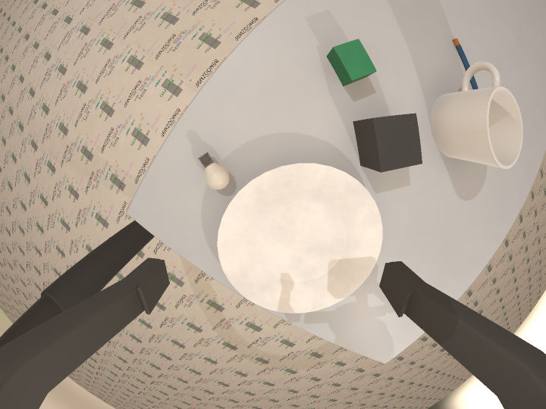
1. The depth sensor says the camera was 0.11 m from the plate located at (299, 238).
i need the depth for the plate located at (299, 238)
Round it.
0.11 m.
